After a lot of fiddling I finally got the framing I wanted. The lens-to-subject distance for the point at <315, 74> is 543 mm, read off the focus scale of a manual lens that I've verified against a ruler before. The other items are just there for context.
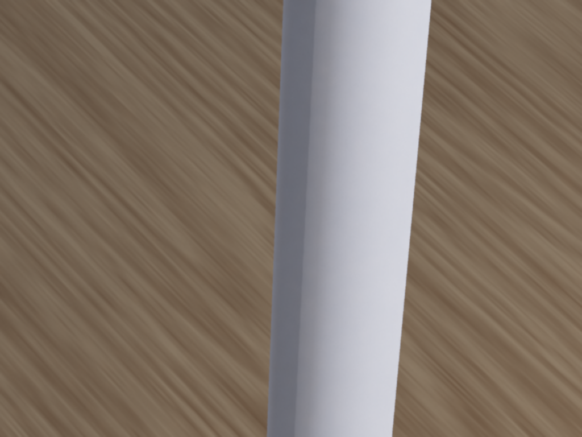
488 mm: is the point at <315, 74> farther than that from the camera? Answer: yes
